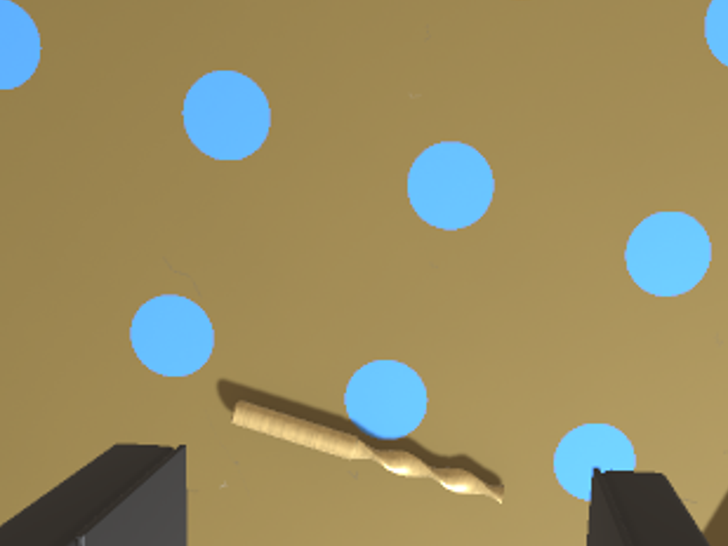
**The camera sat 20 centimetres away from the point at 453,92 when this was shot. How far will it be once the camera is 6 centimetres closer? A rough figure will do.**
14 centimetres.

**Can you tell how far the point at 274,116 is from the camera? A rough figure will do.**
20 centimetres.

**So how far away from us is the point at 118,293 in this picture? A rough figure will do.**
21 centimetres.

